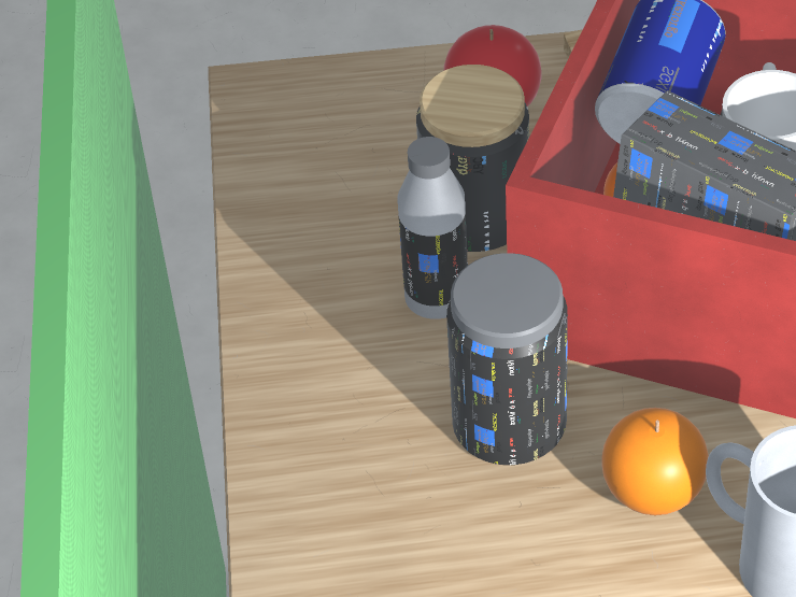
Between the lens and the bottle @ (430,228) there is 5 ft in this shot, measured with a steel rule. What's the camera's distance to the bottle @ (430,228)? 5 ft
